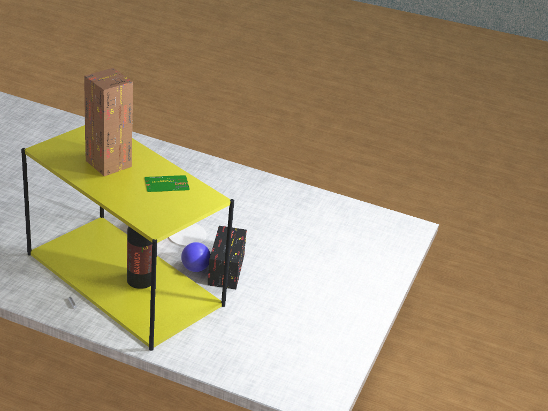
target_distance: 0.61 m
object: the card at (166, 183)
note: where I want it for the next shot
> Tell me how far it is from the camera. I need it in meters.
2.05 m.
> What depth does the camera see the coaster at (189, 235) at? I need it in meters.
2.37 m.
